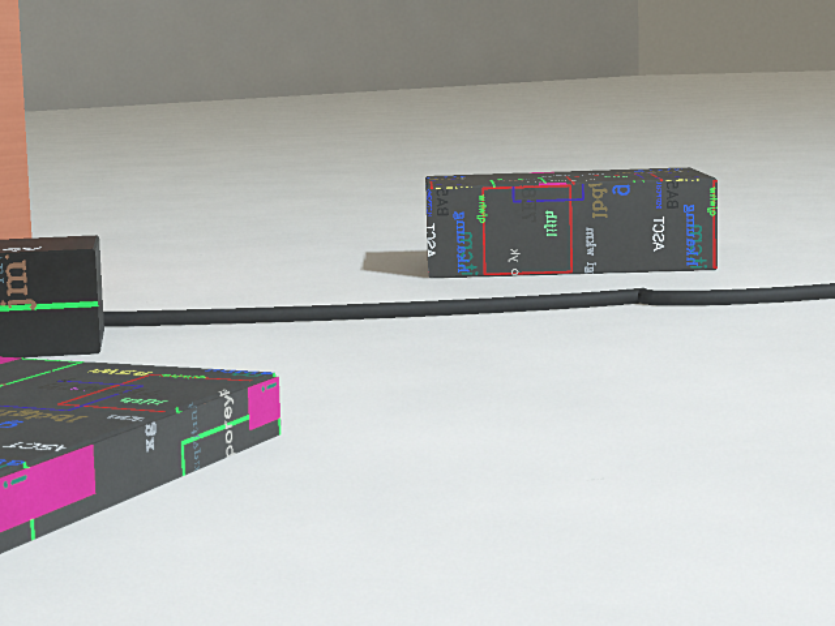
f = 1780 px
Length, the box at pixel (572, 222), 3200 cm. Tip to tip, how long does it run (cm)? That 3200 cm doesn't fit this picture. I'd estimate 12 cm.
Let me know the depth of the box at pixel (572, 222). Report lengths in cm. I'd say 74.7 cm.
